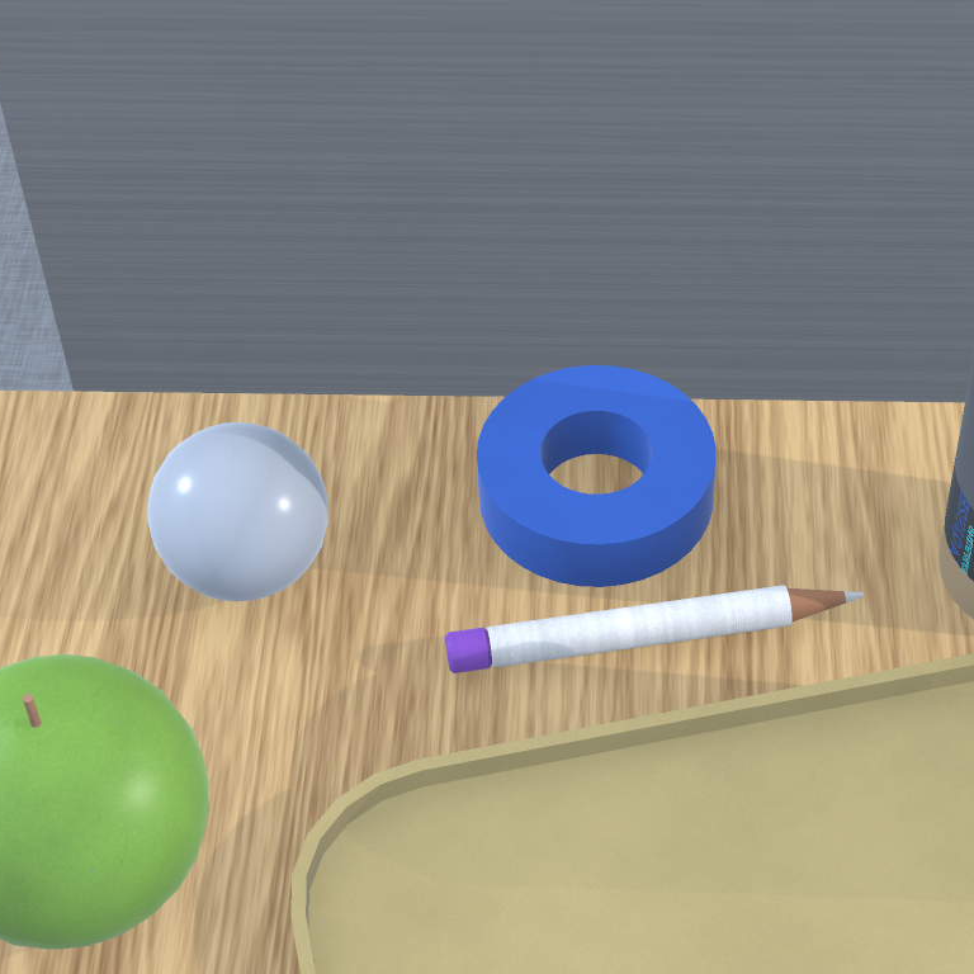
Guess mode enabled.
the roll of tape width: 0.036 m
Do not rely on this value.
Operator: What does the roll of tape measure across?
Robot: Roughly 0.067 m
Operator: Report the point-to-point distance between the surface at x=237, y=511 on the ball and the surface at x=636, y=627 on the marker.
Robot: Roughly 0.112 m
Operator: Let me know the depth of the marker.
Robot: Roughly 0.629 m
